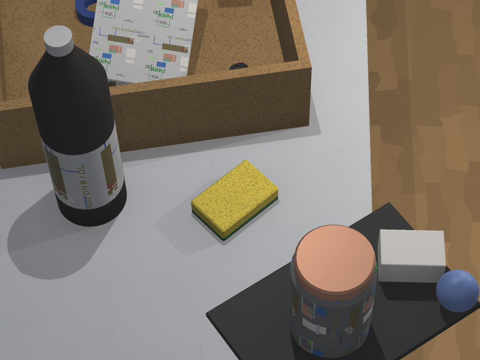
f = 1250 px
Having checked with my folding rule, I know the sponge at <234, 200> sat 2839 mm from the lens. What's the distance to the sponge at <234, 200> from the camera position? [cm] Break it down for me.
Distance from the camera = 283.9 cm, as given
No estimate is needed, so the answer is 283.9 cm.
